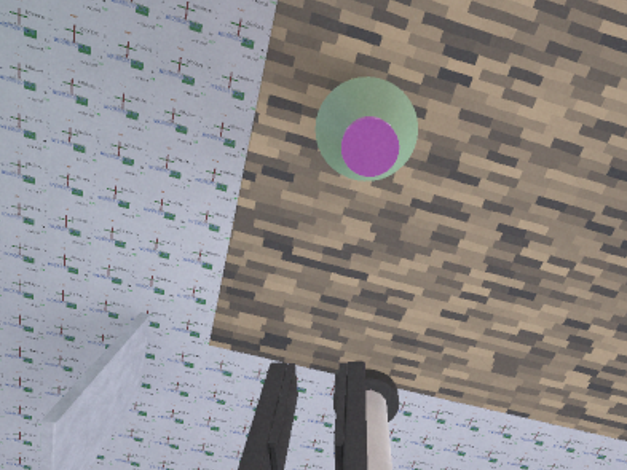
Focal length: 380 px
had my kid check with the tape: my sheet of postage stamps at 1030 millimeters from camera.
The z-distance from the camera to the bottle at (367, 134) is 190 millimeters.
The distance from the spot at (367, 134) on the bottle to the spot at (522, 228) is 325 millimeters.
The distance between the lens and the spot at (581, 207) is 406 millimeters.
